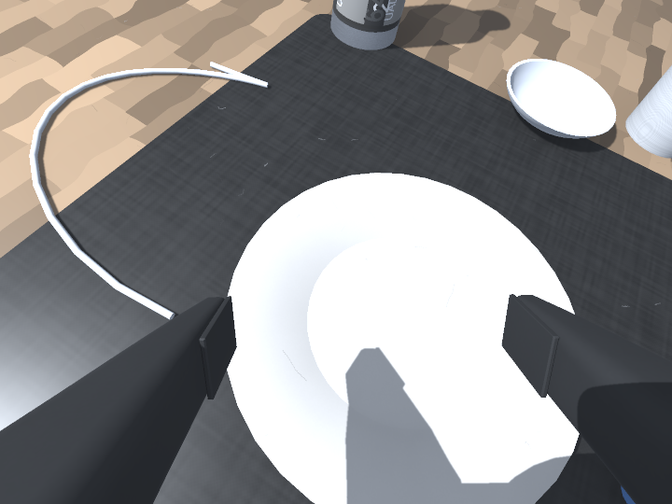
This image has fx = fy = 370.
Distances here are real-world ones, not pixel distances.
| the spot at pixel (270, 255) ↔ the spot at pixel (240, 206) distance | 46 millimeters. |
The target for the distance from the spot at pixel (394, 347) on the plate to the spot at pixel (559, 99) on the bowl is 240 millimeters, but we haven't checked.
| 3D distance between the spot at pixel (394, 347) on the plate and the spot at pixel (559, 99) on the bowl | 262 millimeters. |
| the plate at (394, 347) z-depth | 188 millimeters. |
